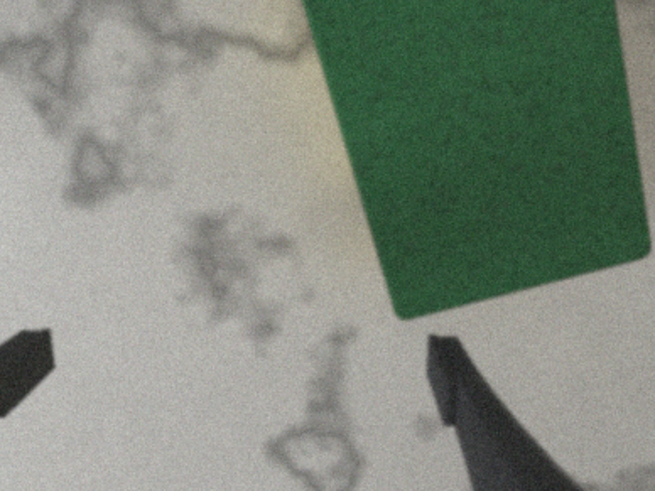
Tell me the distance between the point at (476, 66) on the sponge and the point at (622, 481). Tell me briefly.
About 15.2 centimetres apart.
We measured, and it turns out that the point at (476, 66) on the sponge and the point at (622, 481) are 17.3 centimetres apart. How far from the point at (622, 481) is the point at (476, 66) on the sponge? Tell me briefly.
Straight line: 17.3 centimetres.
